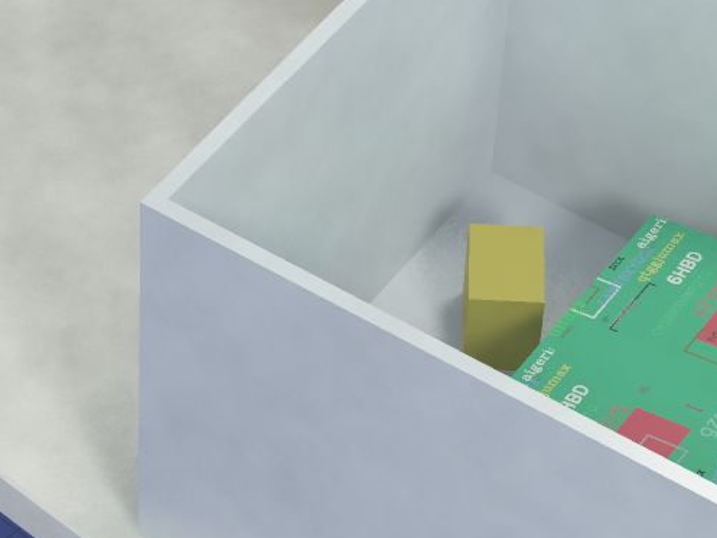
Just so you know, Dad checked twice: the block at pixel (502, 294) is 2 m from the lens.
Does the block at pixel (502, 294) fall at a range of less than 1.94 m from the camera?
Nope.
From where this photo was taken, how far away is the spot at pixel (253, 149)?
1.84 m.
